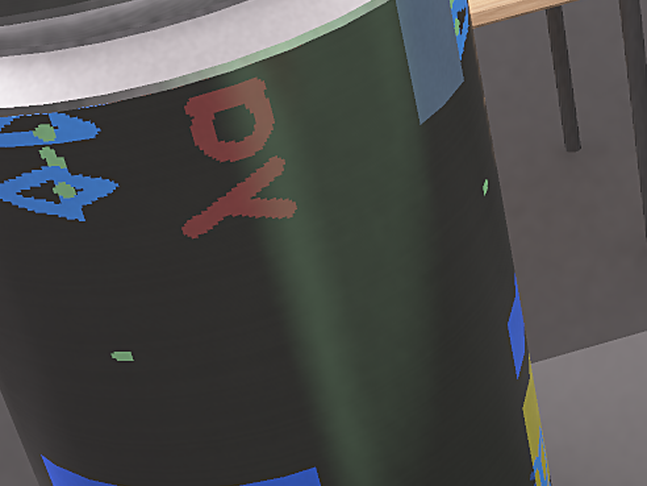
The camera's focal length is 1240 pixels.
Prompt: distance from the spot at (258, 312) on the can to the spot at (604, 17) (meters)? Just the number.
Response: 2.748

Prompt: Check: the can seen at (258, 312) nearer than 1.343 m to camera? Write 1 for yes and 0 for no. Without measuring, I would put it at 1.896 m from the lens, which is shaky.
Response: 1

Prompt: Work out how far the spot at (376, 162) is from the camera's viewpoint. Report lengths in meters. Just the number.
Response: 0.135

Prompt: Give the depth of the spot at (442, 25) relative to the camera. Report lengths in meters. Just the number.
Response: 0.14

